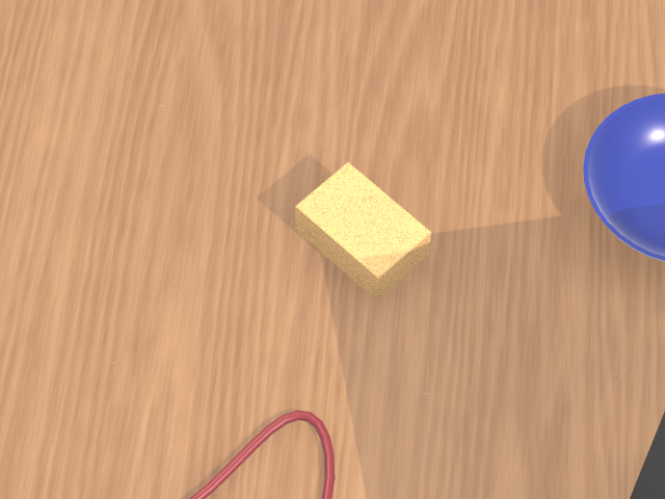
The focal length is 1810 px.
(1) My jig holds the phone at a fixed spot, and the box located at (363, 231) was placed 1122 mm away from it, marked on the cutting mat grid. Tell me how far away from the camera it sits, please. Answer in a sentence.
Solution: The camera is 1122 mm from the box located at (363, 231).
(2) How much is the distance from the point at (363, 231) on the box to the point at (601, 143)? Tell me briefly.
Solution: Straight line: 169 mm.
